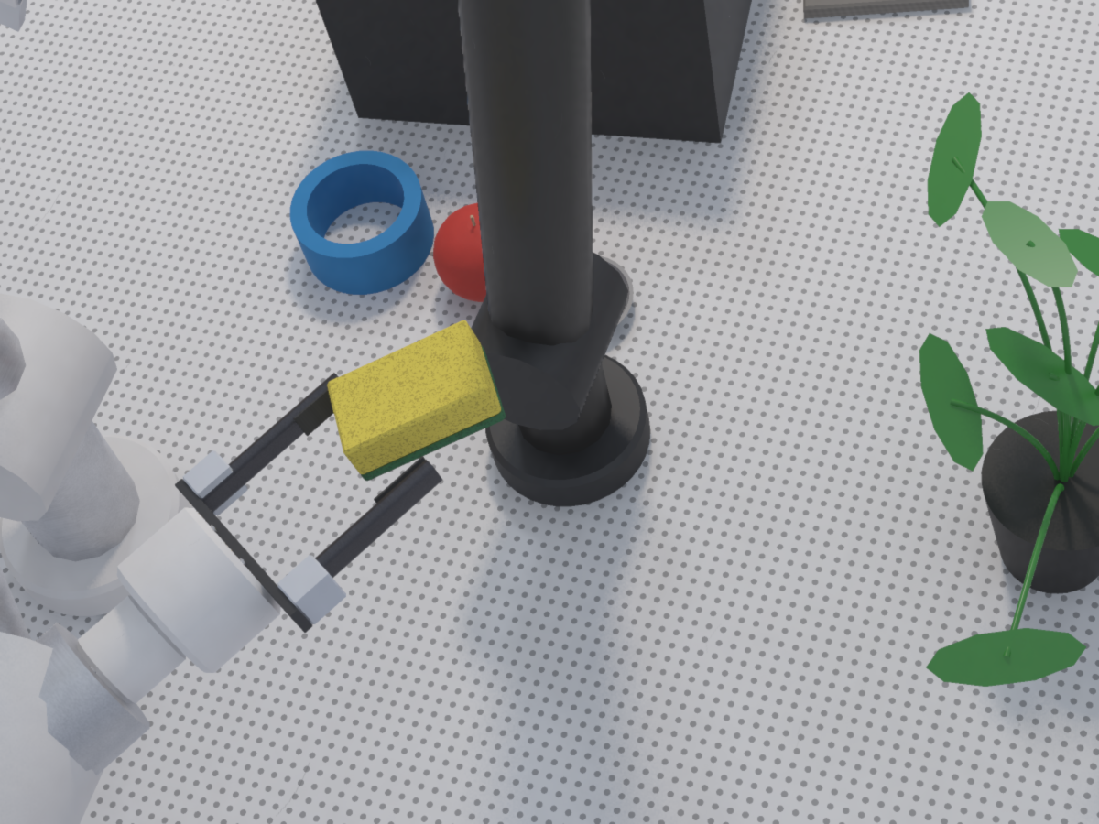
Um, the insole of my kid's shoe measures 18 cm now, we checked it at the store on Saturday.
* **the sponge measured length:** 9 cm.
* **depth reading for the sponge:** 106 cm.
